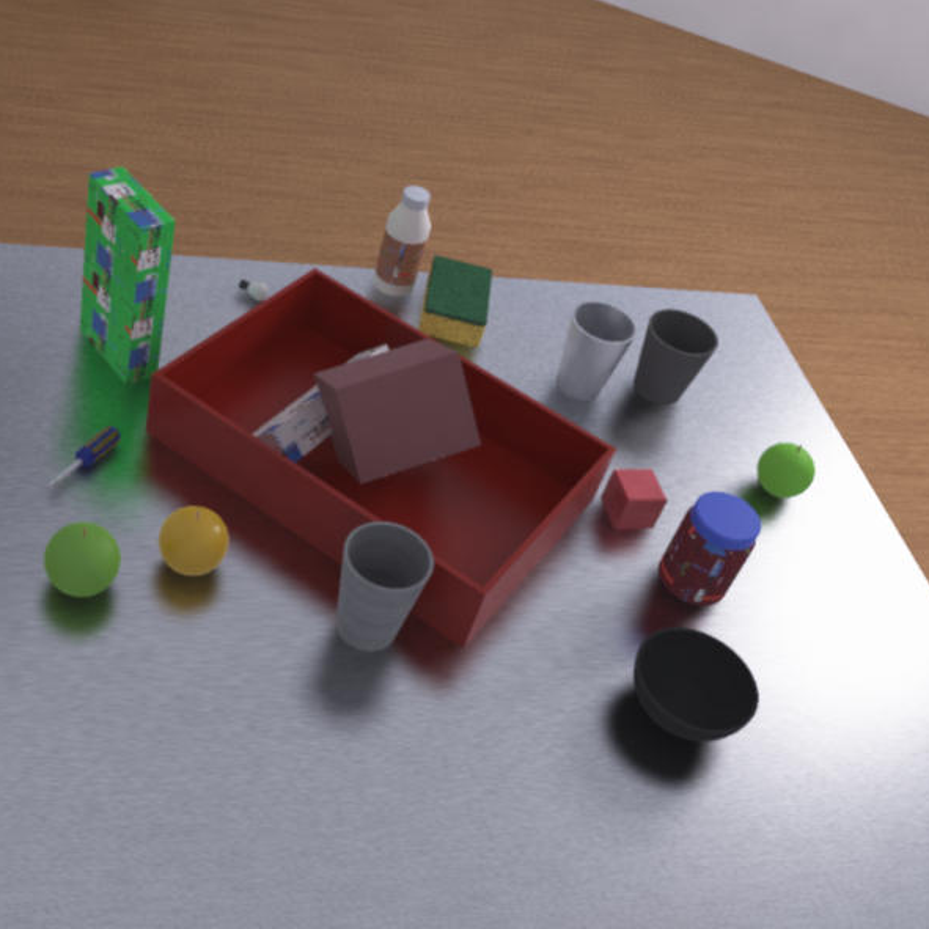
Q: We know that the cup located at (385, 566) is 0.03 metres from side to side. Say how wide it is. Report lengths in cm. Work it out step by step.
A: Real size = 3.0 cm (your figure)
Answer: 3.0 cm
